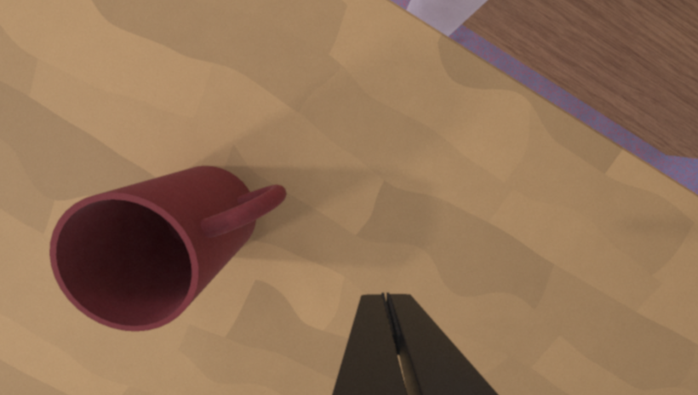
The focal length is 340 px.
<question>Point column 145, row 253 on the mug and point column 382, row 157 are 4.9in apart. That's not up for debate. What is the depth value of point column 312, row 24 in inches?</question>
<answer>6.4in</answer>
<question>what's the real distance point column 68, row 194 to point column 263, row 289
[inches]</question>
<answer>4.6in</answer>
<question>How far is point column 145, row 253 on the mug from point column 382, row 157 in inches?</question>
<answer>4.9in</answer>
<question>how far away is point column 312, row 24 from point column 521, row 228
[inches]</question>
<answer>6in</answer>
